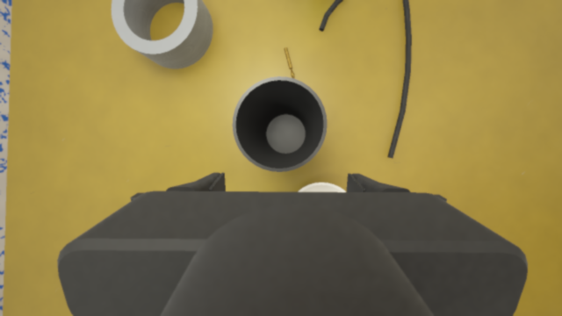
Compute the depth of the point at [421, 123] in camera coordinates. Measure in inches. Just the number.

11.4

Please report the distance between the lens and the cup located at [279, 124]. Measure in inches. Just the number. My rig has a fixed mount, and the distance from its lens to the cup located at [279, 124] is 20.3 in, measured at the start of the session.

20.3

